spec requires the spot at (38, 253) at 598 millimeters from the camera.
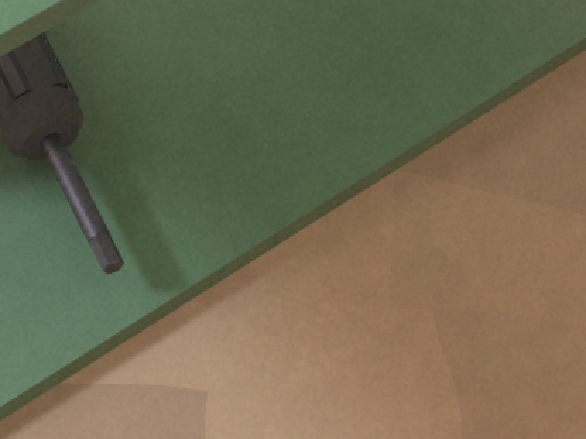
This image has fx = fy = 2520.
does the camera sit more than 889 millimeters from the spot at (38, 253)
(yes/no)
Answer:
no
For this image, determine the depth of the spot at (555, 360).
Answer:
Close to 706 millimeters.
